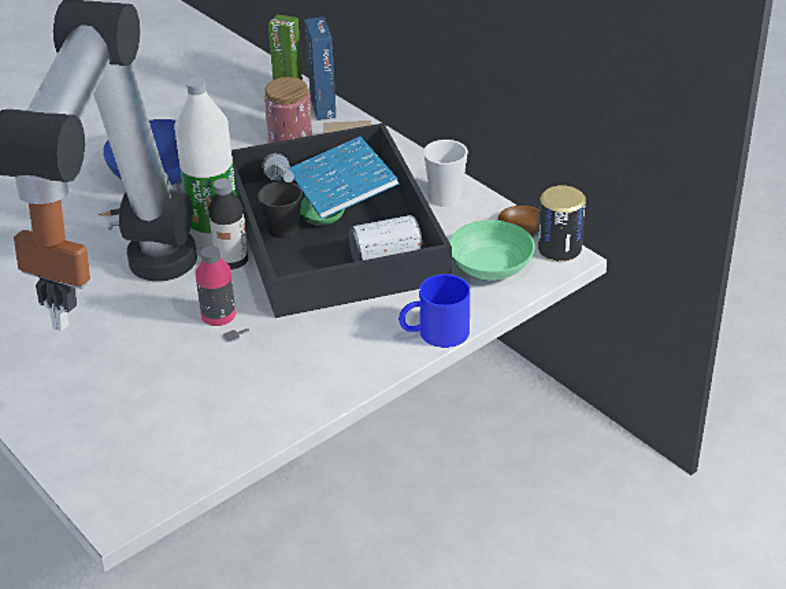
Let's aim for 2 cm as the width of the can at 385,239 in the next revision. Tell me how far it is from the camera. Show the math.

Real size ≈ 5.8 cm
Edges: (381, 220), (388, 254)
Size in the image = sqrt((388 - 381)^2 + (254 - 220)^2) = 35 px
Focal length ≈ 1370 px
Distance = focal length * real size / size in the image = 1370 * 5.8 / 35 = 227.0 cm
